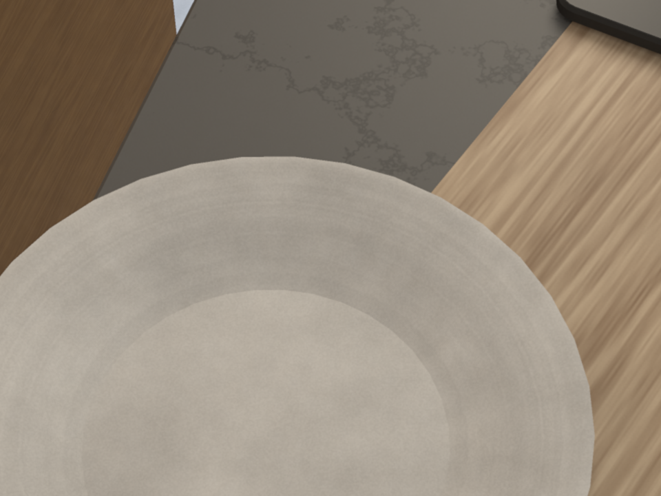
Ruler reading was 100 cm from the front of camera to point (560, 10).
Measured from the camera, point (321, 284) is 88.7 cm away.
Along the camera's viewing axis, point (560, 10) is 100 cm out.
